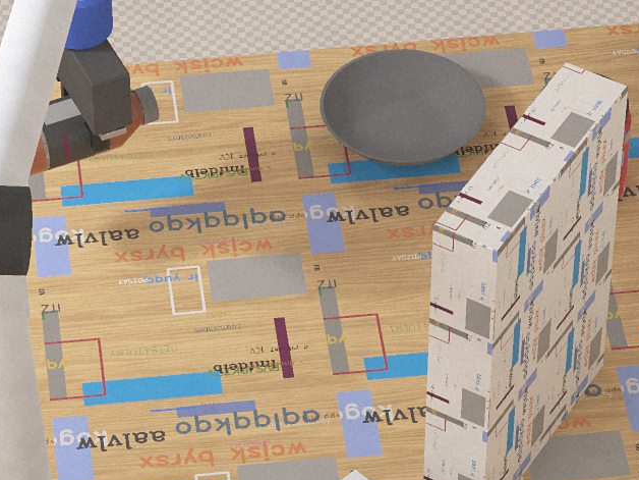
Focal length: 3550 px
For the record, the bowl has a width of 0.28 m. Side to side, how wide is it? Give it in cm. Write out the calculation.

Actual span = 28.0 cm, as given
There's nothing to calculate: the width is 28.0 cm.
